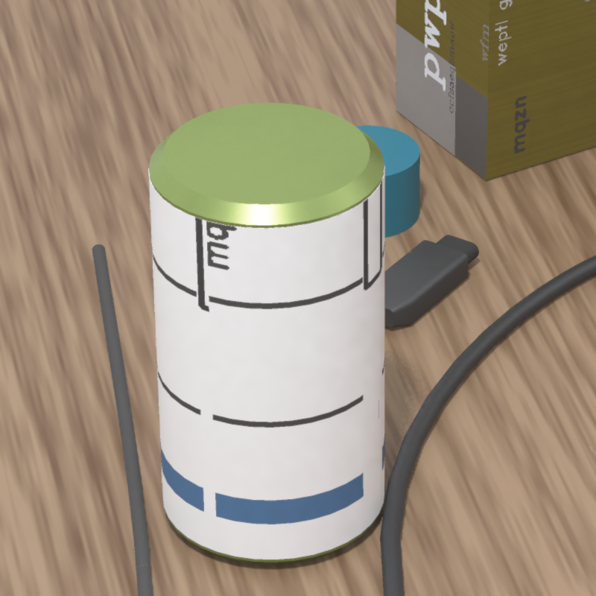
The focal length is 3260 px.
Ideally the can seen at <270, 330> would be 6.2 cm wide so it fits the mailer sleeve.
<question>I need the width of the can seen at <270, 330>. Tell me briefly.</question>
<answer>The true width of the can seen at <270, 330> is 6.5 cm.</answer>
